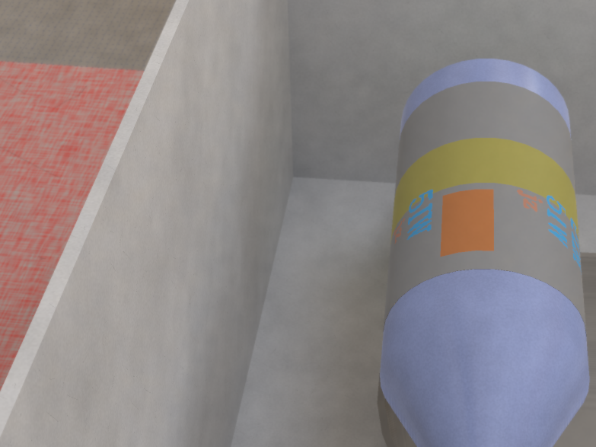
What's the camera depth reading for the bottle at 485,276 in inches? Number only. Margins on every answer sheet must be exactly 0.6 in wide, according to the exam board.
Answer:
15
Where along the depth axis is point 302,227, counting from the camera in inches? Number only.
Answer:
25.1
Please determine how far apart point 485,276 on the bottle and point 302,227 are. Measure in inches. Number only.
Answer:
10.4
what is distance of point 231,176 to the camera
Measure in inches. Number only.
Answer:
18.8
